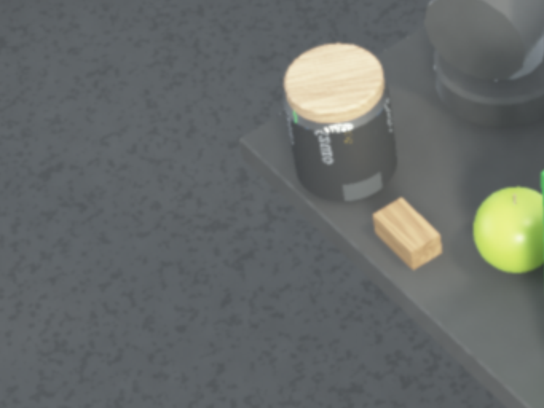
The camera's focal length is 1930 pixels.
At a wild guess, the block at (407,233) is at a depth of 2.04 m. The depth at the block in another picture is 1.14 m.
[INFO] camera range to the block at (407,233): 1.56 m
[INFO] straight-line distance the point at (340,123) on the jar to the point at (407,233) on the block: 0.1 m
